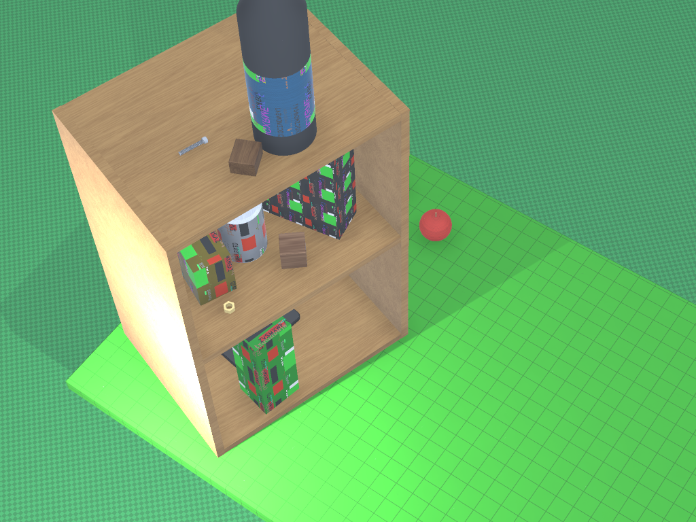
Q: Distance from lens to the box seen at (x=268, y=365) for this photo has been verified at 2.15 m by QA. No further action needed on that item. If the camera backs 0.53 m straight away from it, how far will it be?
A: 2.68 m
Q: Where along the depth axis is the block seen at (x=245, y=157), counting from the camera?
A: 1.79 m
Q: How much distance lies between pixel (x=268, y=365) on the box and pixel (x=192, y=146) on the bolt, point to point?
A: 0.46 m
